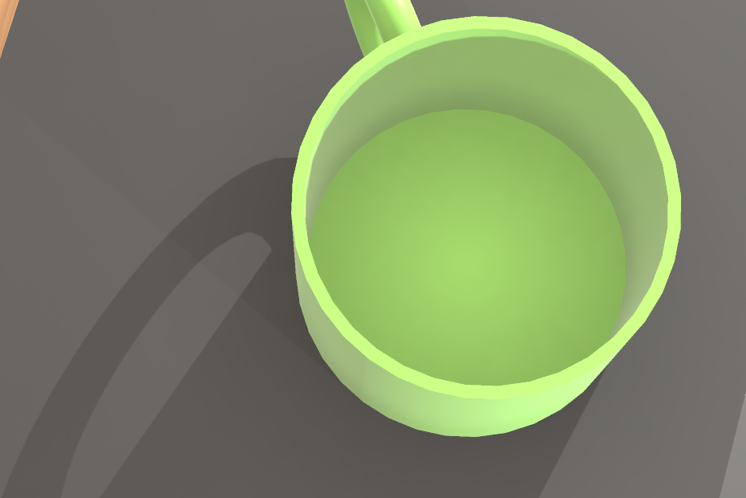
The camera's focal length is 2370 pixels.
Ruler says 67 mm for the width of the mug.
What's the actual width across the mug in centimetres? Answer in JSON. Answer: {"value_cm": 6.7}
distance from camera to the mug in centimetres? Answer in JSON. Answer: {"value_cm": 46.8}
